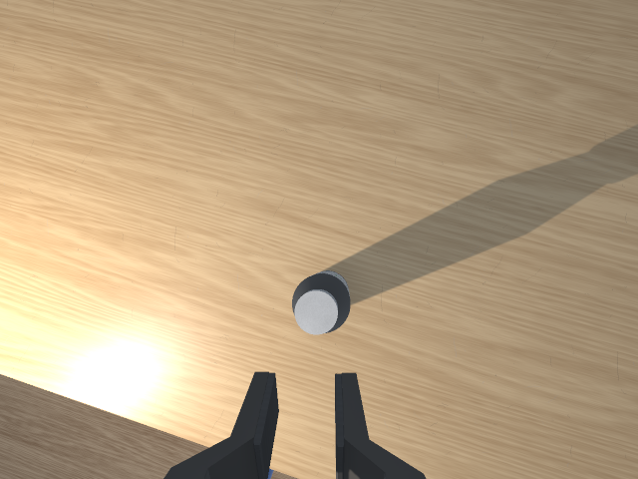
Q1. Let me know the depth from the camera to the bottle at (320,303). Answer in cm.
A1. 22.1

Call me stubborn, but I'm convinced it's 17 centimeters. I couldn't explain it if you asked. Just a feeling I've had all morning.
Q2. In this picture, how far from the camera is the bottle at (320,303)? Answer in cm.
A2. 22.1

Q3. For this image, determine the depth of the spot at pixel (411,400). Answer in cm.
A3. 36.1

